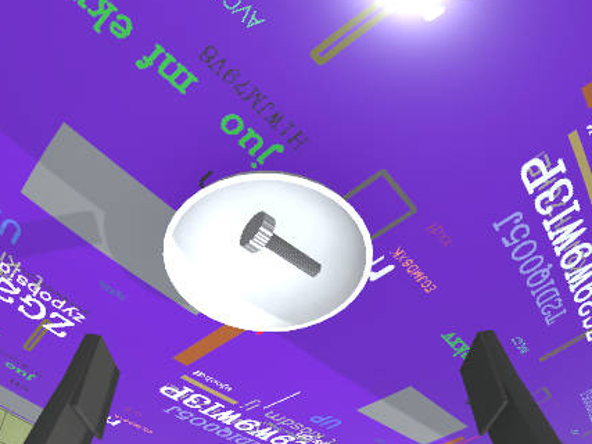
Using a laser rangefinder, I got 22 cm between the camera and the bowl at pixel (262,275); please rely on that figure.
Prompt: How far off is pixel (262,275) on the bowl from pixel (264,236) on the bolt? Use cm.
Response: It comes to 4.5 cm.

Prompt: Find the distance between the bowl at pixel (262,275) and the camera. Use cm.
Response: 22 cm.

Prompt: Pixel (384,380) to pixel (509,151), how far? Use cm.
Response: I get 19.5 cm.

